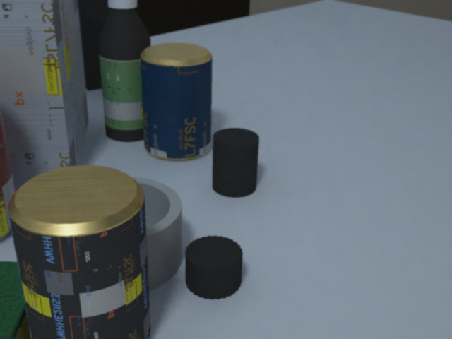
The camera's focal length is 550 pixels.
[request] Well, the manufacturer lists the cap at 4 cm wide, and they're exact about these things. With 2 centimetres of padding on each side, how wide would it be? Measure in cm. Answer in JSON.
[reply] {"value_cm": 8}
